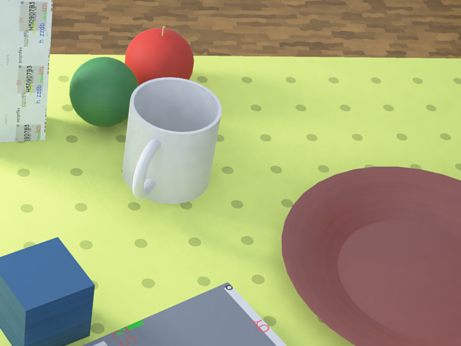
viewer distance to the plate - 1038 millimetres
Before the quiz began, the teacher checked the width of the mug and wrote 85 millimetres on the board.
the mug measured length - 123 millimetres
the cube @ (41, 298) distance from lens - 939 millimetres
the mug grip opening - 85 millimetres
